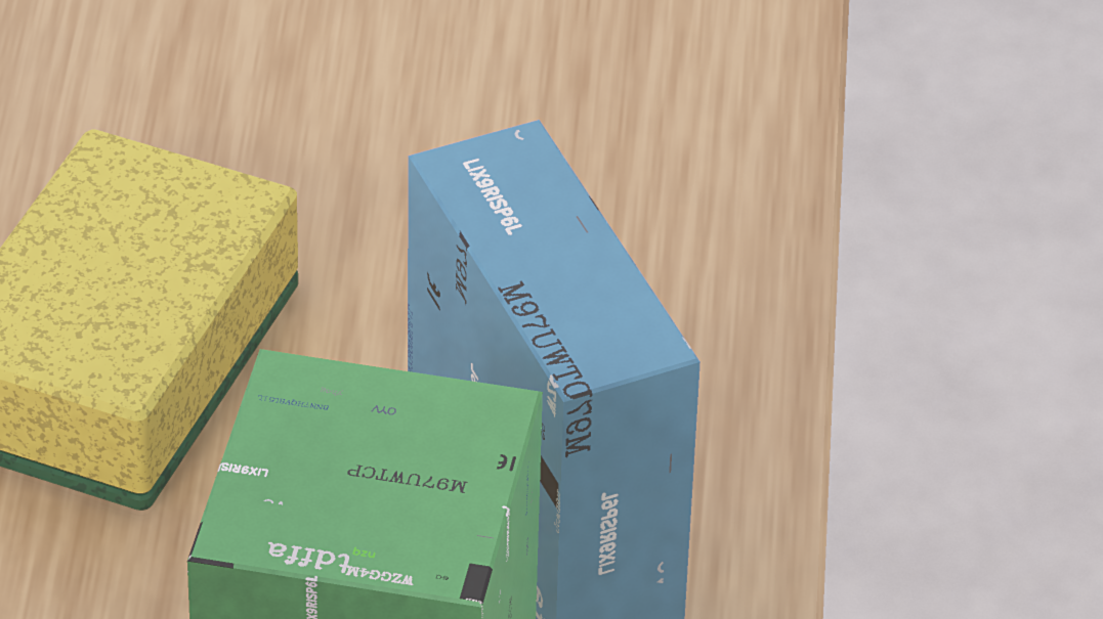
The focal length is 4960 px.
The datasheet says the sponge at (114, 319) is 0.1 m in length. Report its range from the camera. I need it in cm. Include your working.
Actual size ≈ 10.0 cm, as given
Edge pixels: (11, 469), (212, 165)
Size in the image = √((212 − 11)² + (469 − 165)²) = 364 px
Distance = focal length × actual size ÷ size in the image = 4960 × 10.0 ÷ 364 = 136.3 cm
